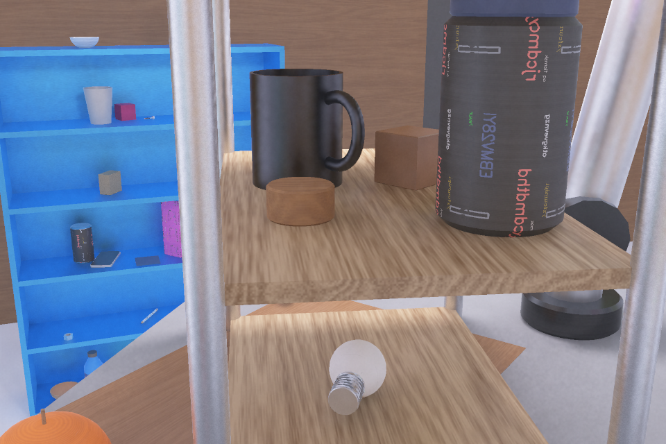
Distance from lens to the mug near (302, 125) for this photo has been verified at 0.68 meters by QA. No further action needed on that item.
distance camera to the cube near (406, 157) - 0.71 meters
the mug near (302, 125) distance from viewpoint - 0.68 meters
